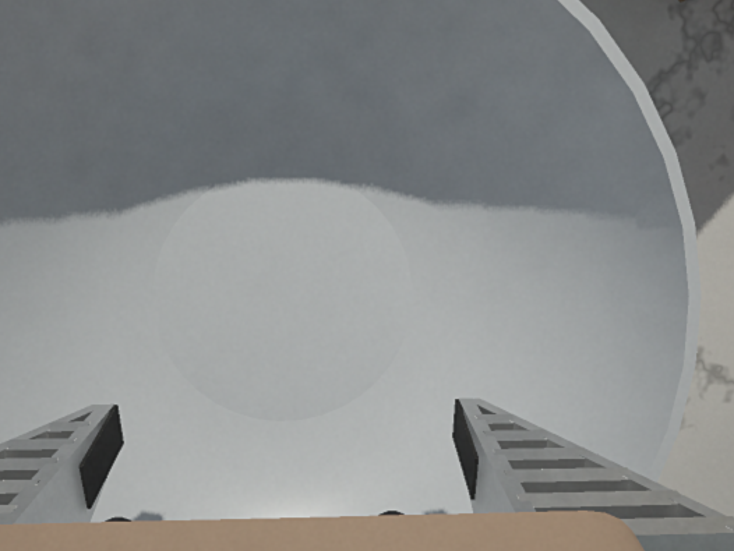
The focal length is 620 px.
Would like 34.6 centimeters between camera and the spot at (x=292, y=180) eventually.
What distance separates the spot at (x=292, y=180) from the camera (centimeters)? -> The spot at (x=292, y=180) sits about 18.3 centimeters away.
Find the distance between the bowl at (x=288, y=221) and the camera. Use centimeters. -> I'd estimate 18.5 centimeters.
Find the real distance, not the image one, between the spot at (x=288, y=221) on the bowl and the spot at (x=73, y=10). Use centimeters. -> It comes to 7.6 centimeters.
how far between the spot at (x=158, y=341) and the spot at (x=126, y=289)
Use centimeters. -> They're about 1.8 centimeters apart.
